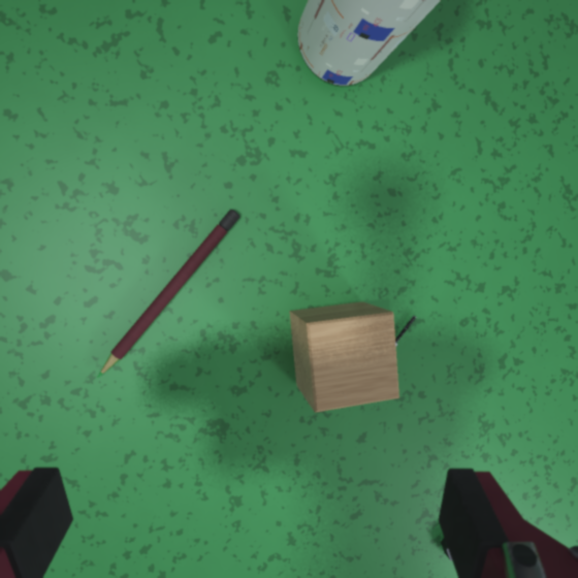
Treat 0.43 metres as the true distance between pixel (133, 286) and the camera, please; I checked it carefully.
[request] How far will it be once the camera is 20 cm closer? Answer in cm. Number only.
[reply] 23
